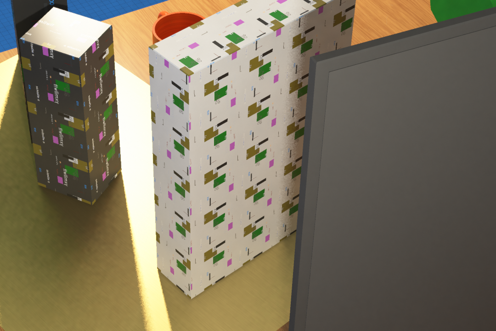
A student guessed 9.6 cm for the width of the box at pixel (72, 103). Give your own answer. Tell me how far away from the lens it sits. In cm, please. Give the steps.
True size: about 9.7 cm
Endpoints: (28, 108), (117, 103)
Size in pixels = sqrt((117 - 28)^2 + (108 - 103)^2) = 89 px
Focal length: about 1150 px
Depth = focal length * true size / size in pixels = 1150 * 9.7 / 89 = 125.3 cm
